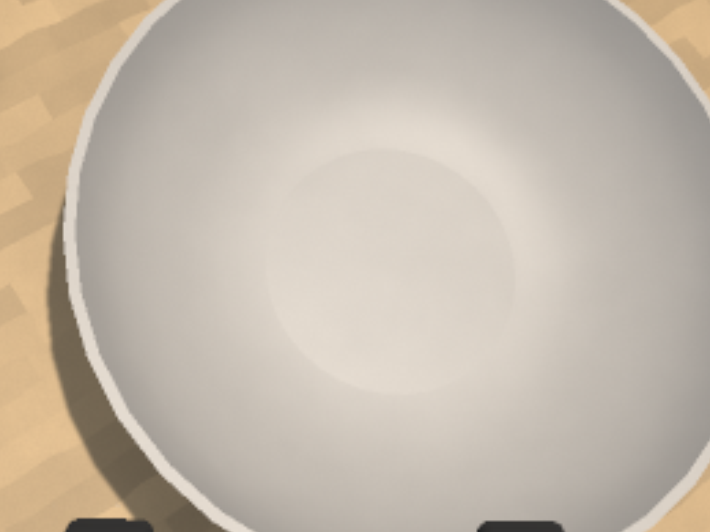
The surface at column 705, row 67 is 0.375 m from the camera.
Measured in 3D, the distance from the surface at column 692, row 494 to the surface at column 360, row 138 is 0.149 m.
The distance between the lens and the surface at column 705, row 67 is 0.375 m.
